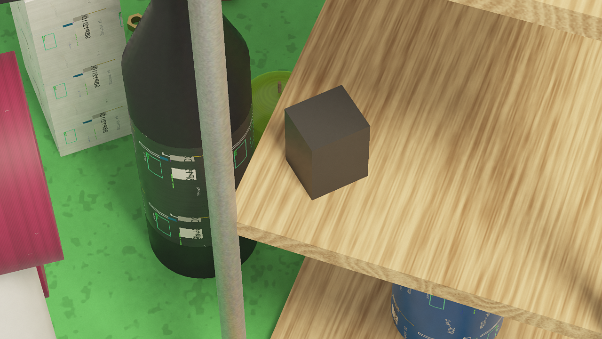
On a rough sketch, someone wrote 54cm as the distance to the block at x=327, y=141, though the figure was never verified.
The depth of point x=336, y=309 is 100cm.
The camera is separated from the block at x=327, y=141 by 75.2cm.
